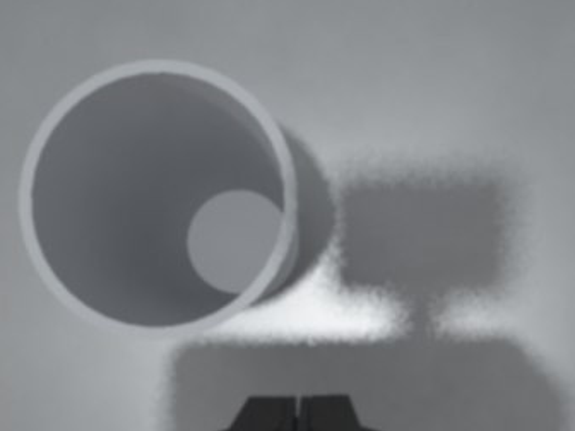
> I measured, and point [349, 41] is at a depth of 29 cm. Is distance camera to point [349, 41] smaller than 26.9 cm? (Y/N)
N
